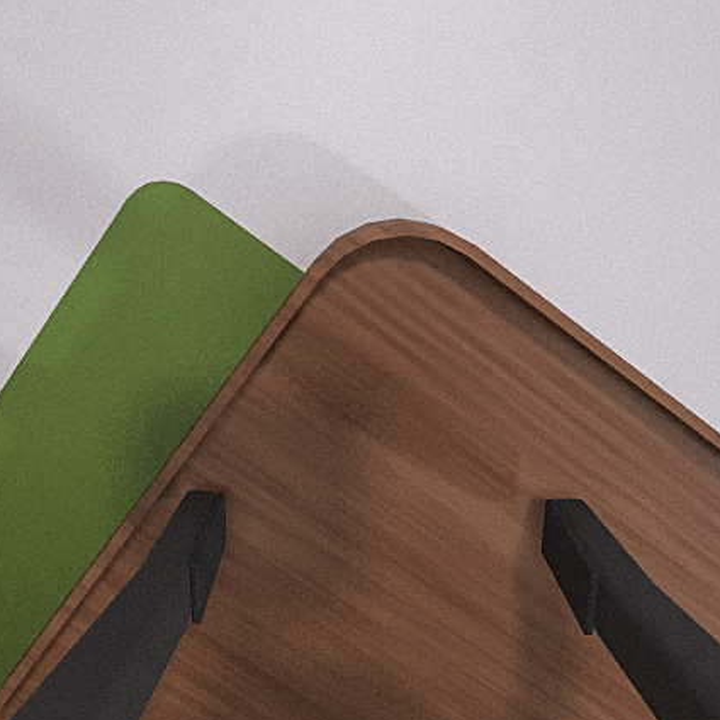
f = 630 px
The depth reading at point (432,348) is 13.9 centimetres.
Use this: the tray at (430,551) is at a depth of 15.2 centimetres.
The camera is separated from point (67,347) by 13.8 centimetres.
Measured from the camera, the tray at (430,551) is 15.2 centimetres away.
